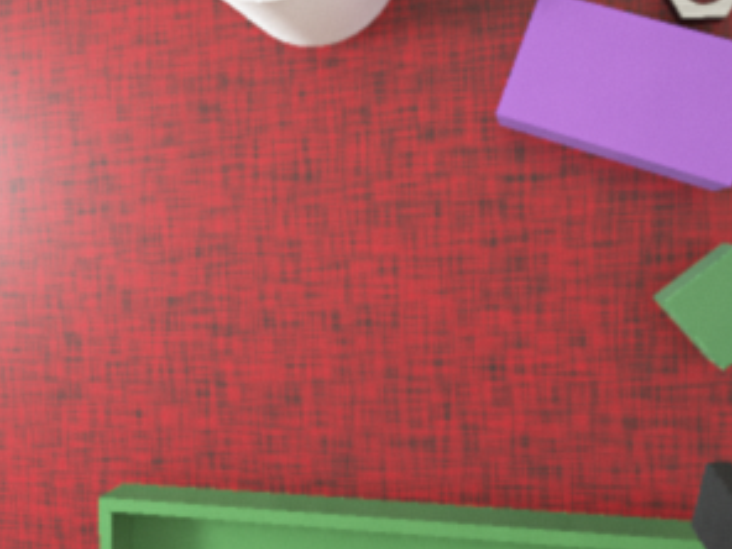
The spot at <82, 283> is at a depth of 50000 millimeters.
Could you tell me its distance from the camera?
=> It looks closer to 428 millimeters, so I'd double-check that 50000 millimeters.
